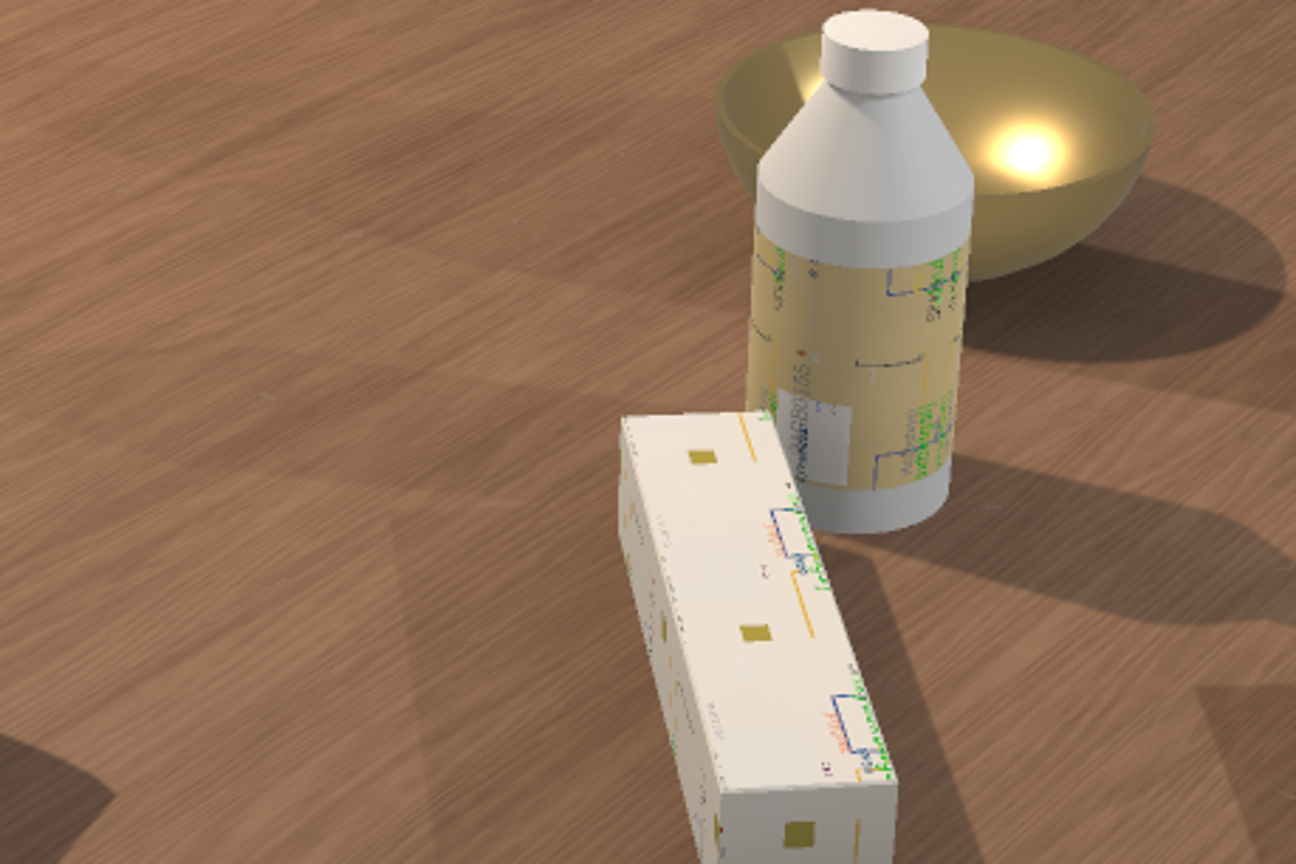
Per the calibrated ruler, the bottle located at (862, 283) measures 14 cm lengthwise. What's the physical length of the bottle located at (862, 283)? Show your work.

Actual span = 14.0 cm (given)
There's nothing to calculate: the length is 14.0 cm.
